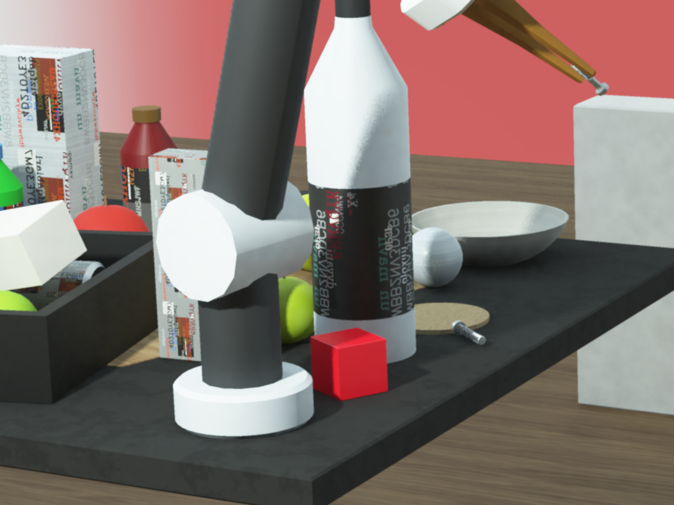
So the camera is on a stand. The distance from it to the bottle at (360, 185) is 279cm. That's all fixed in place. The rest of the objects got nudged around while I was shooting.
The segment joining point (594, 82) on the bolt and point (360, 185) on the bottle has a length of 56cm.
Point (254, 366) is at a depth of 260cm.
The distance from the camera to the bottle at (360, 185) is 279cm.
